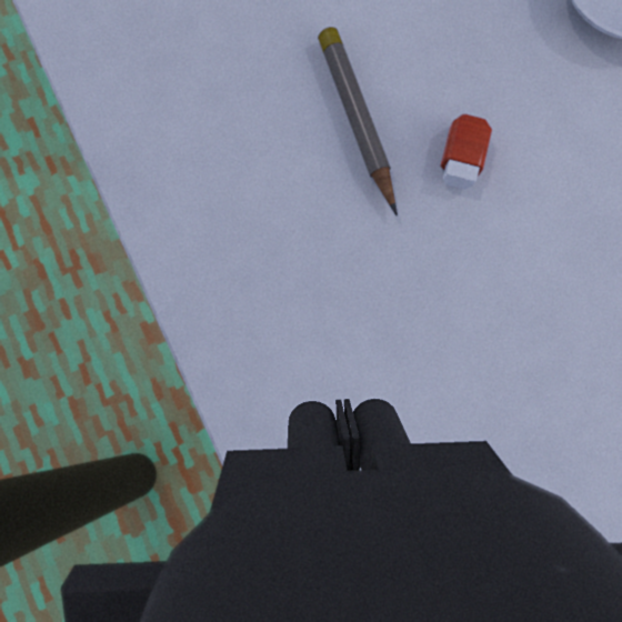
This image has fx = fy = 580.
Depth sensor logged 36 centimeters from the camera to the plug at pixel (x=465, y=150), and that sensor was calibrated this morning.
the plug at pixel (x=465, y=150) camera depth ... 36 centimeters
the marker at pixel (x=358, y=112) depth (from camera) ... 36.6 centimeters
